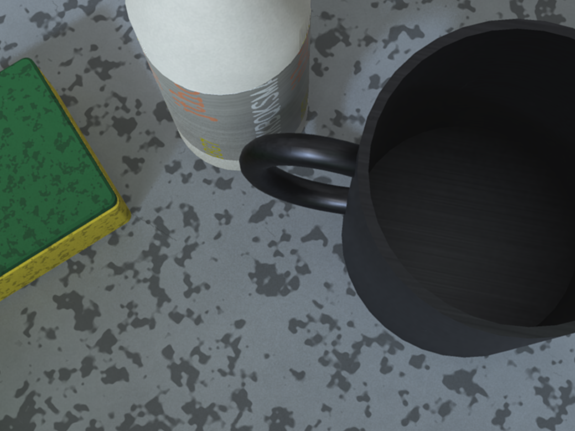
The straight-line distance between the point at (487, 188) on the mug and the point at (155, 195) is 12.5 cm.
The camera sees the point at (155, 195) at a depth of 34.7 cm.
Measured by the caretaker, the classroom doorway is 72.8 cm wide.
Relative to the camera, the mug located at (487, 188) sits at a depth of 34.2 cm.
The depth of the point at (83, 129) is 35.3 cm.
